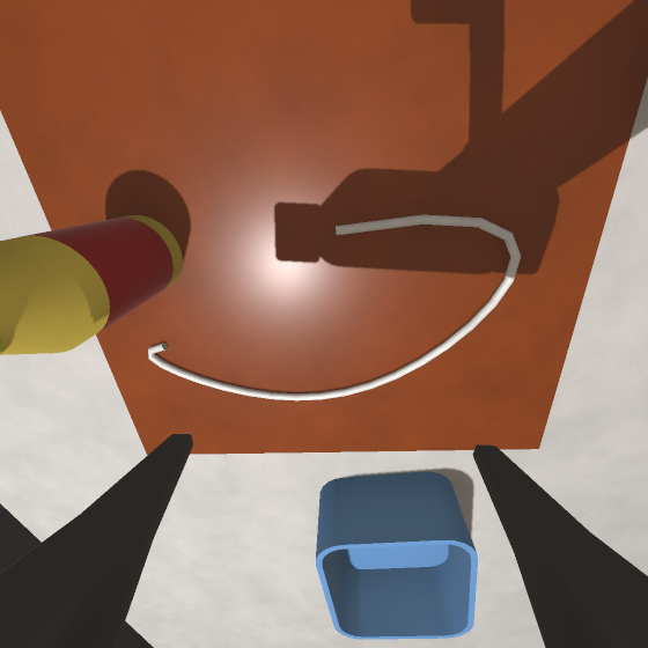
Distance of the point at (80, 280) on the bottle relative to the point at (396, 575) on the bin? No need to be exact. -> 45cm.
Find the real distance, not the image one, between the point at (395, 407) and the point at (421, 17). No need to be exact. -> 27cm.
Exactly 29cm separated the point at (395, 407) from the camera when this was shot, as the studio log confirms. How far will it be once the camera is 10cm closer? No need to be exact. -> 19cm.
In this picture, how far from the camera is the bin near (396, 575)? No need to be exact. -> 39cm.
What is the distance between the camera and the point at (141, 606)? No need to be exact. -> 47cm.
